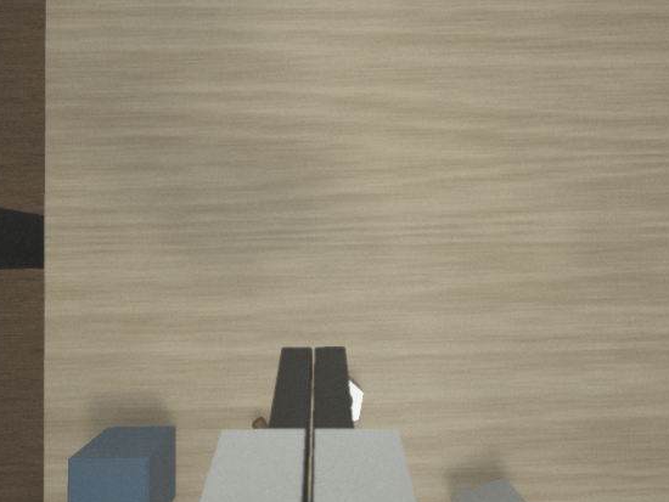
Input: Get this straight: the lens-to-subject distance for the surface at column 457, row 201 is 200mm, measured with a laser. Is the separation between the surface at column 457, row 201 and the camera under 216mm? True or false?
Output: true
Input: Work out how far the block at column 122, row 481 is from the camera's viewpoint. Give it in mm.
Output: 156mm
